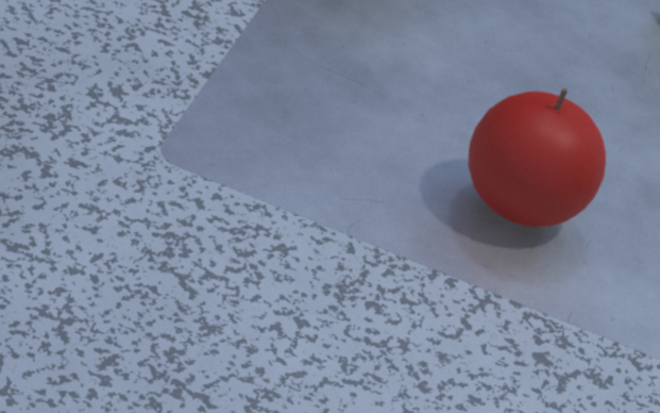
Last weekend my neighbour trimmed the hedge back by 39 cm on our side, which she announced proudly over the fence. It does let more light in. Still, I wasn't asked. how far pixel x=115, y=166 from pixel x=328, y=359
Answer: approximately 13.2 cm
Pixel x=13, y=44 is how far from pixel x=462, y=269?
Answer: approximately 22.5 cm
